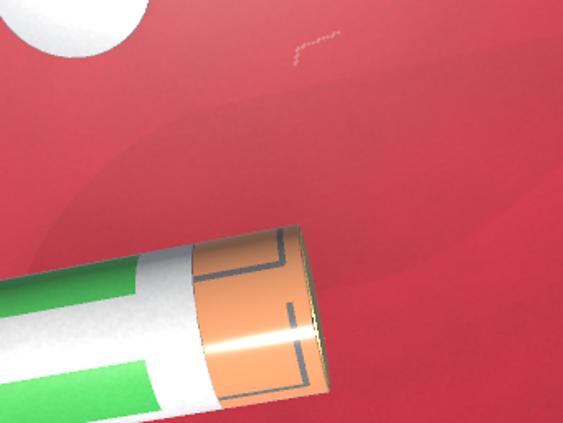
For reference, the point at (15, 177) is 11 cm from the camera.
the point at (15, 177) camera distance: 11 cm
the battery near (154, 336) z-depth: 10 cm
